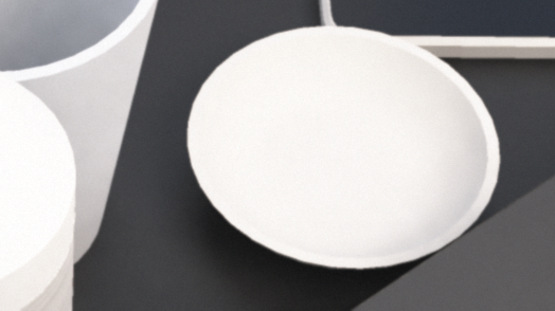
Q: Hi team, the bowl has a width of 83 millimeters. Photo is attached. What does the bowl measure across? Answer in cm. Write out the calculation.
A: Real span = 8.3 cm (as stated)
There's nothing to calculate: the width is 8.3 cm.
